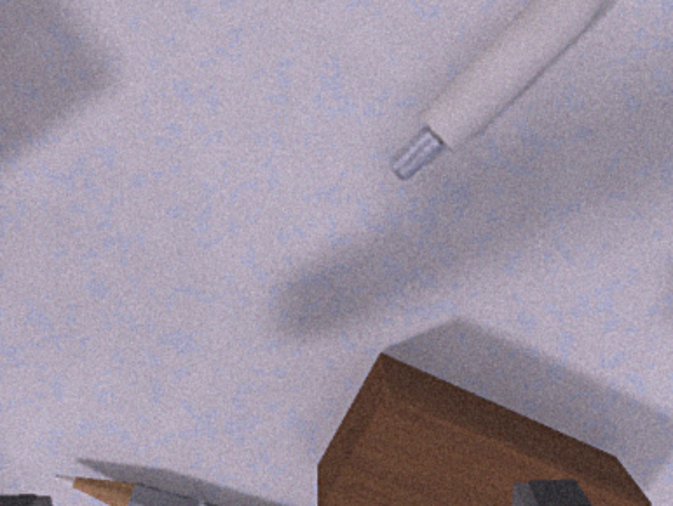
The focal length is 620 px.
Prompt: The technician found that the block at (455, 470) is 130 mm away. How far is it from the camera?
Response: 130 mm.

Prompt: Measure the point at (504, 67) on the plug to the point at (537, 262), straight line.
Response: 45 mm.

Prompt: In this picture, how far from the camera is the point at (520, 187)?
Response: 132 mm.

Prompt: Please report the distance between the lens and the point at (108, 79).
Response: 124 mm.

